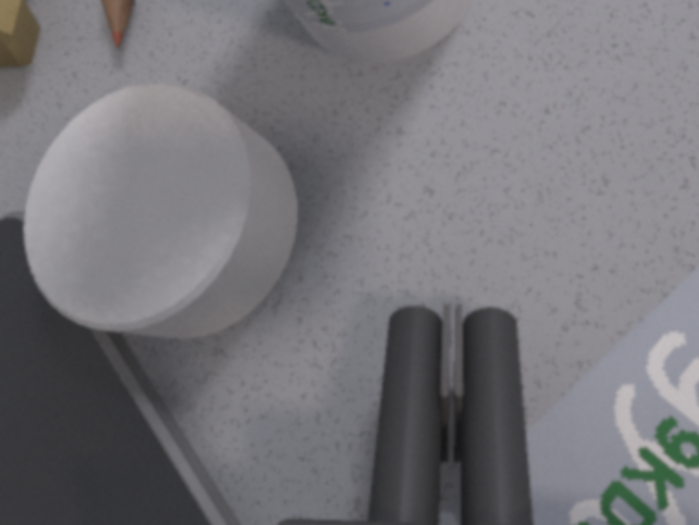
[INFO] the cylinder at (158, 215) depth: 14cm
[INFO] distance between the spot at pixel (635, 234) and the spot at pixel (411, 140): 6cm
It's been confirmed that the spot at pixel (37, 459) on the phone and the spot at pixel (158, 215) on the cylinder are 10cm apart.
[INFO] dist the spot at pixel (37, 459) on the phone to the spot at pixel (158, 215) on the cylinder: 10cm
